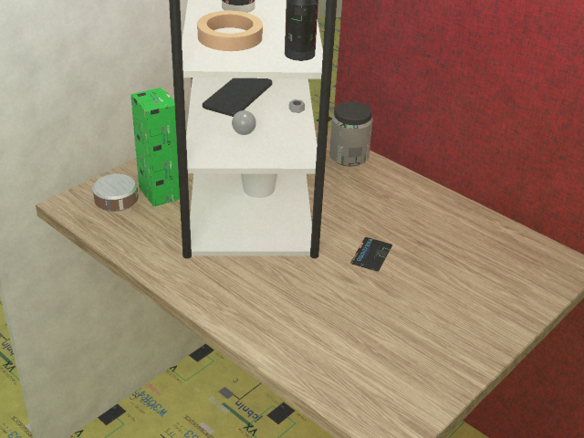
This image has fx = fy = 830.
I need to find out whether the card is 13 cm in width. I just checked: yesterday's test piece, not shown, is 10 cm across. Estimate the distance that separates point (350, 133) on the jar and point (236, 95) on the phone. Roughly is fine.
About 26 cm
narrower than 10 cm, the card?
Yes
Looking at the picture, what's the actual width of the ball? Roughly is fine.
About 4 cm
